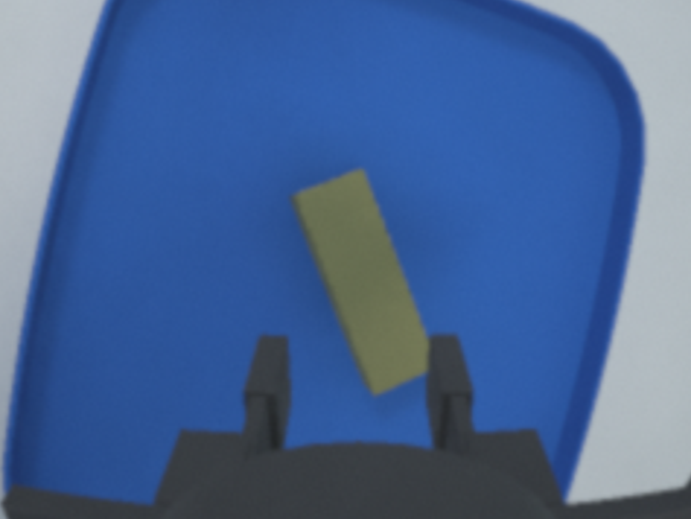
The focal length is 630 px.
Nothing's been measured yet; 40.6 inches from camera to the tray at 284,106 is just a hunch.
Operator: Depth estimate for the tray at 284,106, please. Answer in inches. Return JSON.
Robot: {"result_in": 9.2}
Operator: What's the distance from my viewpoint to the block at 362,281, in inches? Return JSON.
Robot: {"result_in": 9}
